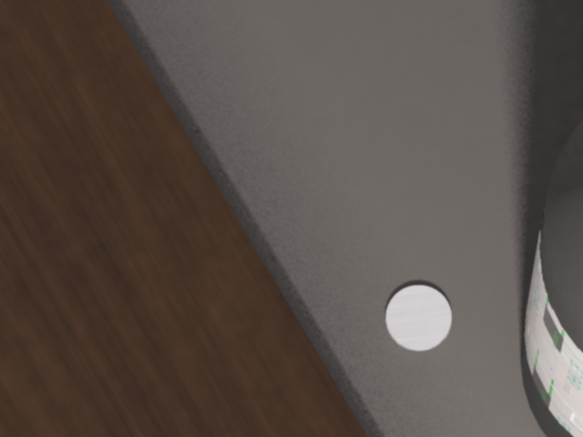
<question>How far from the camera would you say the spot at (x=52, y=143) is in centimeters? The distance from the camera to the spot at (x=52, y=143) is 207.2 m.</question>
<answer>That 207.2 m doesn't fit this picture. I'd estimate 207.2 centimetres.</answer>
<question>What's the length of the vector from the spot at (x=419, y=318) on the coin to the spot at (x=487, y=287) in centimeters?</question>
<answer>2.2 centimetres</answer>
